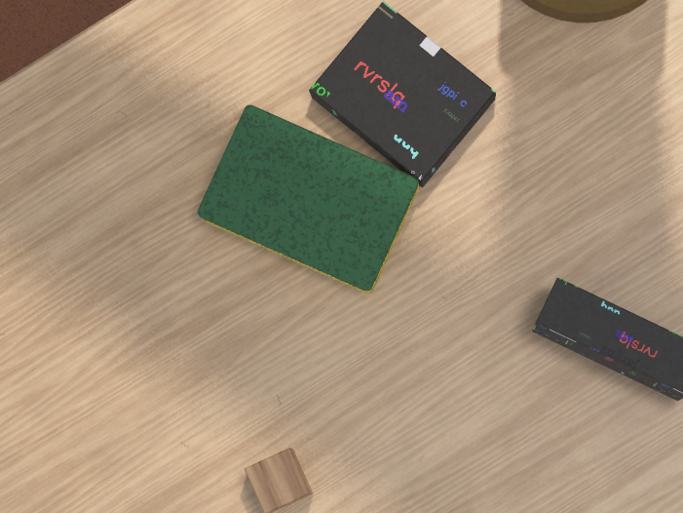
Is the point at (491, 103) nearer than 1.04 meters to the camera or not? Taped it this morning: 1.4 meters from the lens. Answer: Nope
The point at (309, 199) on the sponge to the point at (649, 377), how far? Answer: Approx. 0.22 meters
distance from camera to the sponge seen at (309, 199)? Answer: Approx. 1.38 meters
